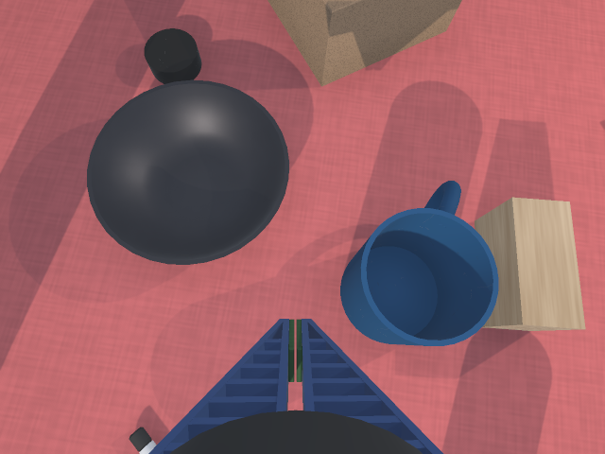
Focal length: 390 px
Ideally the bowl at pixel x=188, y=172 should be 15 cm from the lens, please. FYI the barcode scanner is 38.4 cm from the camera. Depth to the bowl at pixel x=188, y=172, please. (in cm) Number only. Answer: 31.1
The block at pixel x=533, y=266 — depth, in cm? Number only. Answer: 24.8
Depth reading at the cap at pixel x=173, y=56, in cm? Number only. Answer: 32.3
